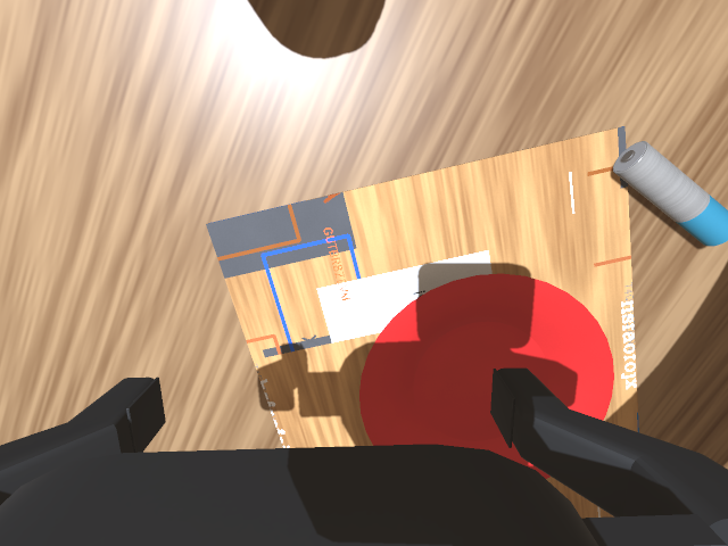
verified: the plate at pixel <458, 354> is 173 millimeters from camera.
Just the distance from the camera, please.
173 millimeters

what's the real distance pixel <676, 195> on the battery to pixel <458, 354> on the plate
Around 97 millimeters

